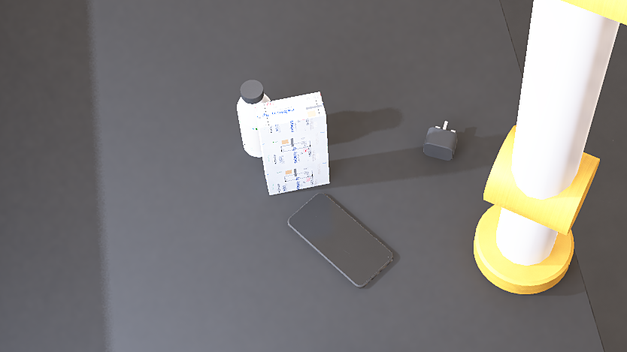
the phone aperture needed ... 0.07 m
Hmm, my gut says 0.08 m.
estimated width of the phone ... 0.07 m
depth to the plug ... 1.55 m
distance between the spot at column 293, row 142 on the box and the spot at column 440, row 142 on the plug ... 0.22 m
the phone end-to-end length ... 0.14 m
